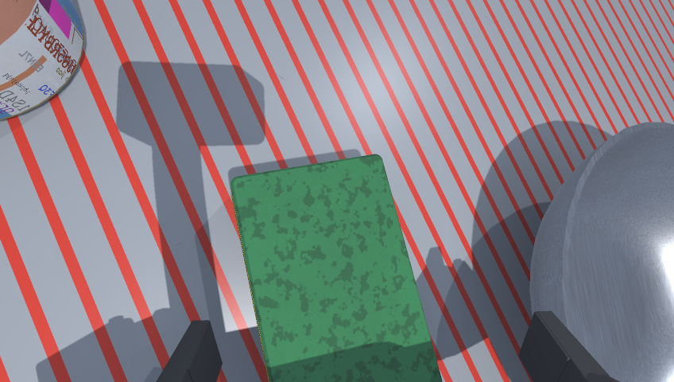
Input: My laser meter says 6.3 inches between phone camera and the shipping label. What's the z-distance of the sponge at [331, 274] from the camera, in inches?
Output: 4.6 inches.
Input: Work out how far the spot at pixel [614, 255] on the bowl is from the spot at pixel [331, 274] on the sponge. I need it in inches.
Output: 7.6 inches.
